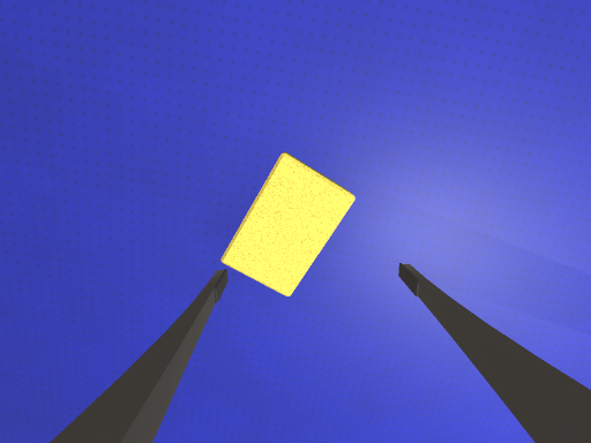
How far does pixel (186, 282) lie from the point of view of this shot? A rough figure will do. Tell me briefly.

I'd estimate 23 cm.

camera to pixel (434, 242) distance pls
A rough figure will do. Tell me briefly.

Pixel (434, 242) sits about 22 cm away.

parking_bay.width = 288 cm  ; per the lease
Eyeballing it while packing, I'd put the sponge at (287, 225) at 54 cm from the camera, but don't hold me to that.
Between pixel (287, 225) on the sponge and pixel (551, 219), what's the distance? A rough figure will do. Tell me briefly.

21 cm or so.

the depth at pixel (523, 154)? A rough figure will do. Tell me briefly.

It's roughly 20 cm from the lens.

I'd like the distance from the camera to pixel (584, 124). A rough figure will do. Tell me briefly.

Maybe 20 cm.

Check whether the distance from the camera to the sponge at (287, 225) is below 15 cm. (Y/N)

N

